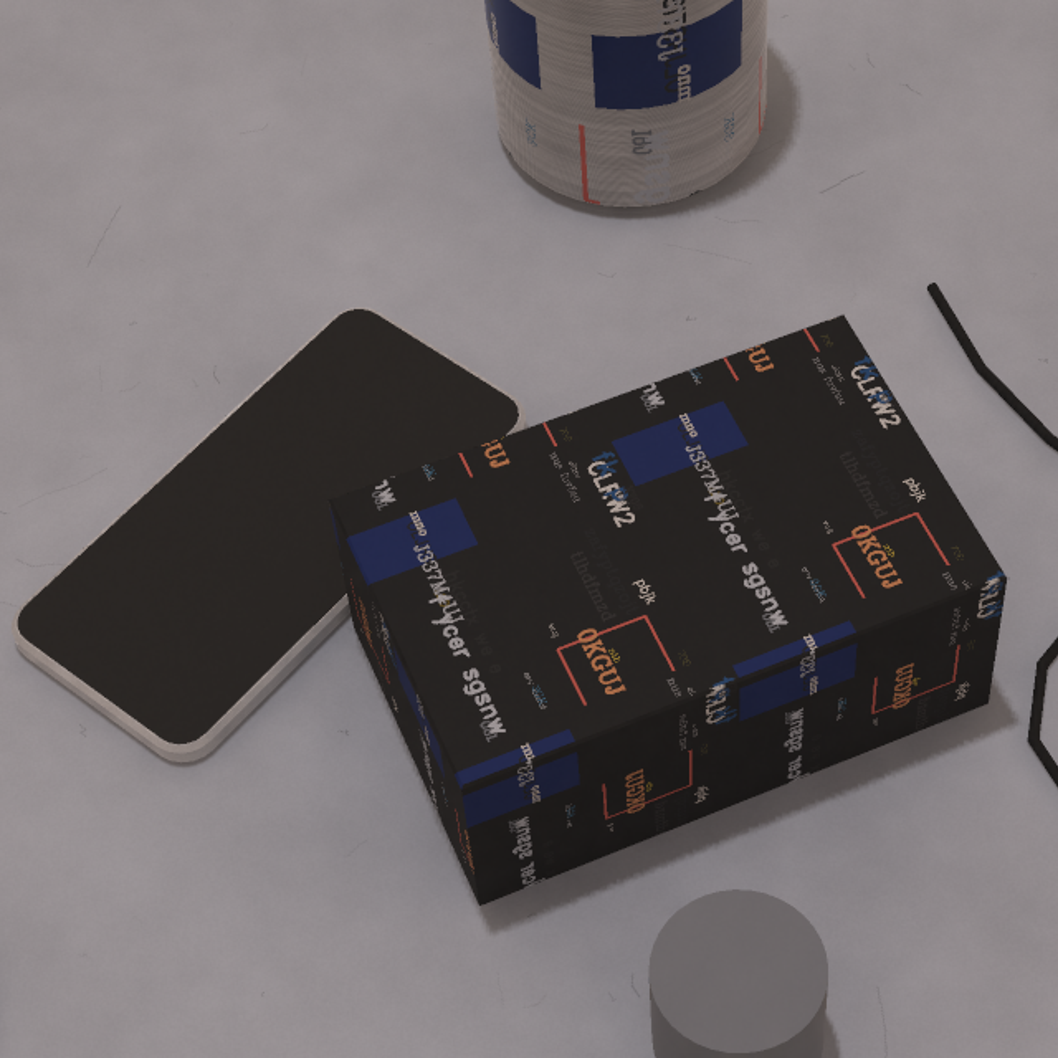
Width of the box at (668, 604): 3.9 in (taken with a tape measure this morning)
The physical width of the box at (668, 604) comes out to 3.9 in.
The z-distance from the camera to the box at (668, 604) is 24.6 in.
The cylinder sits 23.5 in from the camera.
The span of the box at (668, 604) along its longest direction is 5.5 in.
